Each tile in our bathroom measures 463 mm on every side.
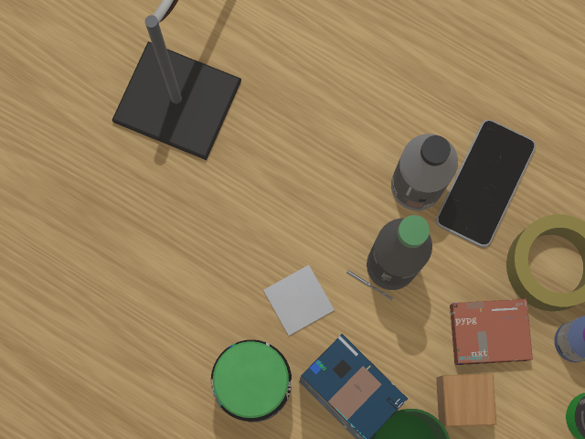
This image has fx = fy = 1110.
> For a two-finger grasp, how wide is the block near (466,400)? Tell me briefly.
My estimate is 63 mm.
